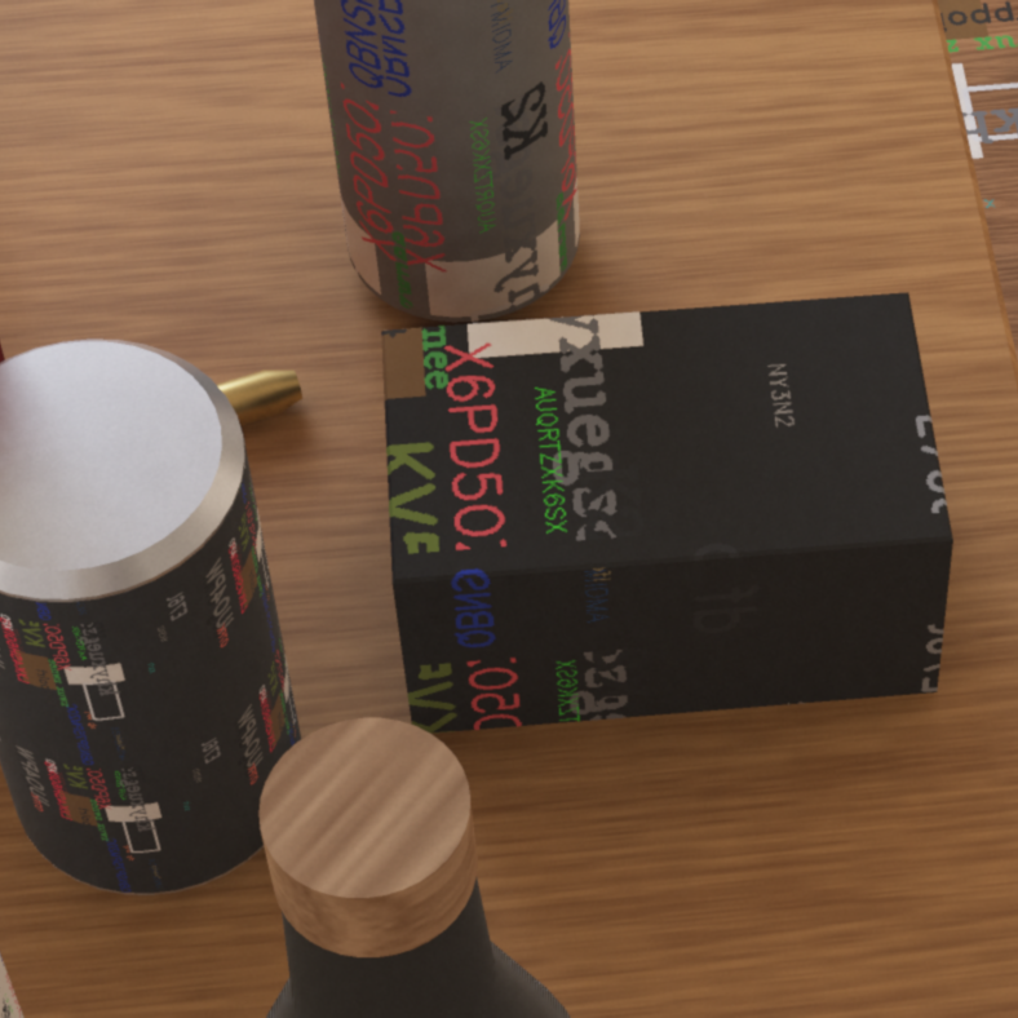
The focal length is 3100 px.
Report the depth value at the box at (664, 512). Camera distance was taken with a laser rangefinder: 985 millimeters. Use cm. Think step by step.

Distance = 98.5 cm (from the question)
No estimate is needed, so the answer is 98.5 cm.
